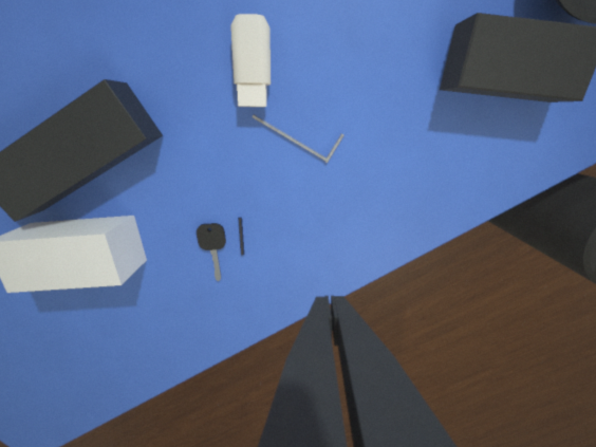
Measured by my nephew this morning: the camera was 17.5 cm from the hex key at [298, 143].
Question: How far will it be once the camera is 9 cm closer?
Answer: 8.5 cm

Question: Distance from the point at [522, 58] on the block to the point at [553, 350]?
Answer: About 115.5 cm

